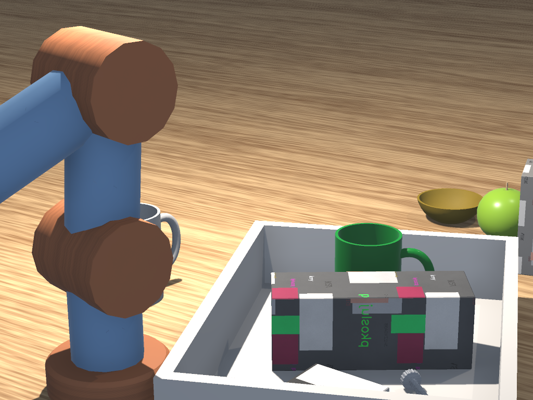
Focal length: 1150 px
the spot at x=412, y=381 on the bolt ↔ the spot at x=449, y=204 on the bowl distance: 21.2 inches
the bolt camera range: 42.8 inches
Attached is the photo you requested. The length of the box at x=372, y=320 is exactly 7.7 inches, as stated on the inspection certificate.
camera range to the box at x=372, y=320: 43.9 inches
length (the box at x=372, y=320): 7.7 inches
